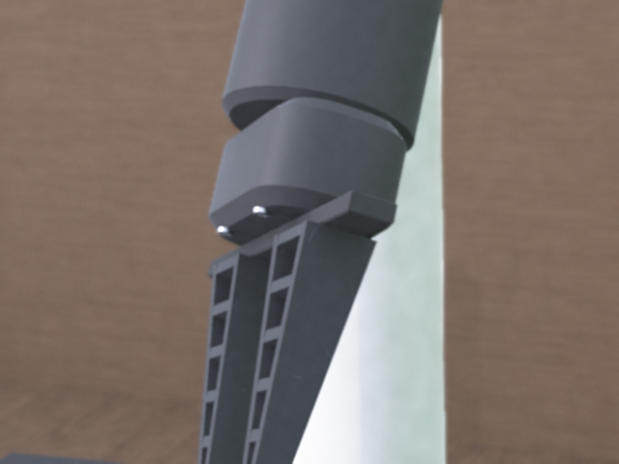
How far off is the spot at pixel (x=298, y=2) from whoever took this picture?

The camera is 0.441 m from the spot at pixel (x=298, y=2).

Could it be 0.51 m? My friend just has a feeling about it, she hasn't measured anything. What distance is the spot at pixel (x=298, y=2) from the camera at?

Approximately 0.441 m.

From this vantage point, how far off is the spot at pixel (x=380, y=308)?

0.713 m.

